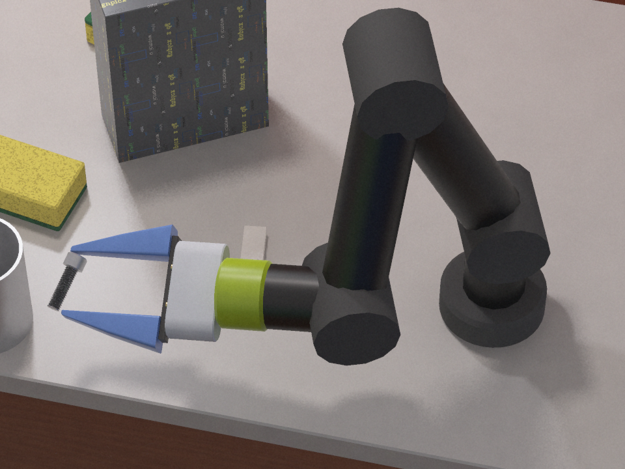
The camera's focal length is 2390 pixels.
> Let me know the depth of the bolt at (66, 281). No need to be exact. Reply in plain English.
The camera is 2.1 m from the bolt at (66, 281).
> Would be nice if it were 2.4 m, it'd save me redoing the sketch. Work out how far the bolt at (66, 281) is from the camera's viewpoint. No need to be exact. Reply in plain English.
Approximately 2.1 m.
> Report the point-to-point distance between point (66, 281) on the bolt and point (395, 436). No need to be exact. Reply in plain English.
~0.3 m
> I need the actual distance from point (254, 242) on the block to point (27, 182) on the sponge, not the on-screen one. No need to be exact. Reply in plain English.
Estimated: 0.2 m.
